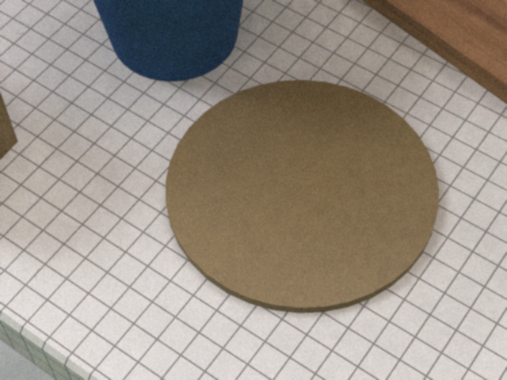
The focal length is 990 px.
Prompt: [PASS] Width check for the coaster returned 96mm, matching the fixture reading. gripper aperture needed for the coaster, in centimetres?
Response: In reality, the coaster is 9.6 cm wide.

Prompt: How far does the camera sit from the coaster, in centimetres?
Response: The z-distance from the camera to the coaster is 34.8 cm.

